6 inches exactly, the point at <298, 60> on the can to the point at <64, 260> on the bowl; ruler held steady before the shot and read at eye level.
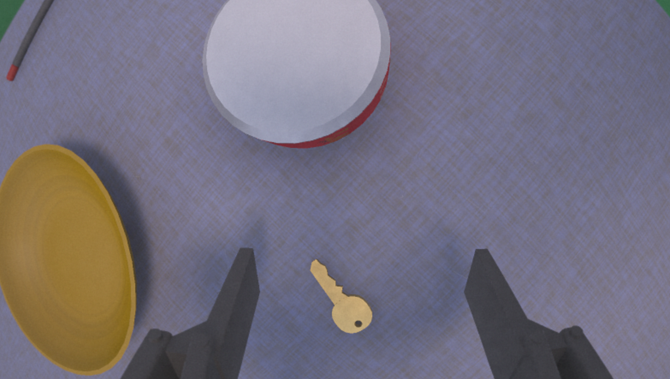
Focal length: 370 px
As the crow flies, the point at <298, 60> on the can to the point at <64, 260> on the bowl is 6 inches.
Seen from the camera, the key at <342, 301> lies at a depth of 5 inches.
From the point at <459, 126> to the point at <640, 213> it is 4 inches.
